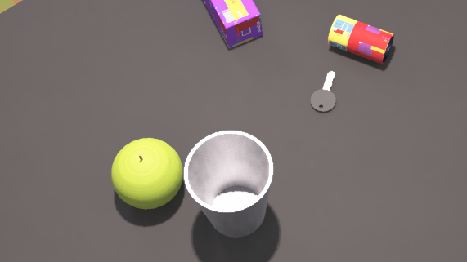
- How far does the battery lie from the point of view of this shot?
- ~882 millimetres
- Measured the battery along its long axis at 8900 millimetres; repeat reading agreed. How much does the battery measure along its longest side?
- I think there's been a mix-up: it looks like 63 millimetres, not 8900 millimetres.
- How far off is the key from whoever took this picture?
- ~880 millimetres
